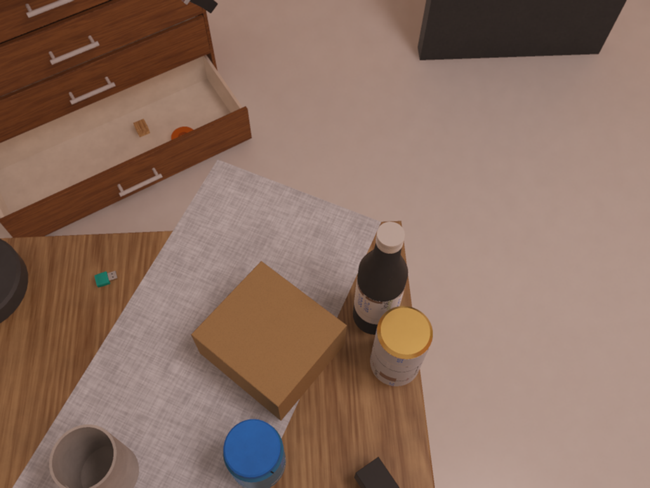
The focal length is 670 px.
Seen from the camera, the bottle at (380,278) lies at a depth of 770 millimetres.
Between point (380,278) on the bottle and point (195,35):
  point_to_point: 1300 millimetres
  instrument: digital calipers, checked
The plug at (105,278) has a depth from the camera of 946 millimetres.
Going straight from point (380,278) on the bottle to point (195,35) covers 1300 millimetres.
